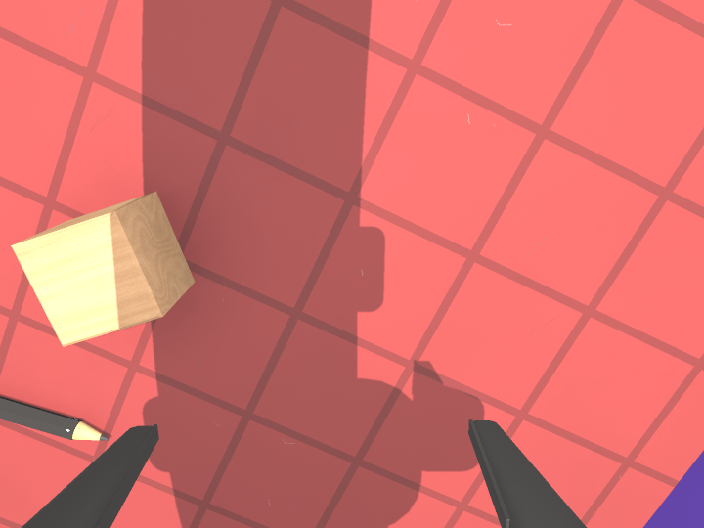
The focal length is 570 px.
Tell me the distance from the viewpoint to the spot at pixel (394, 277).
Maybe 23.9 cm.
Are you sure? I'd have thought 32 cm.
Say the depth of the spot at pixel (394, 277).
It's 23.9 cm away.
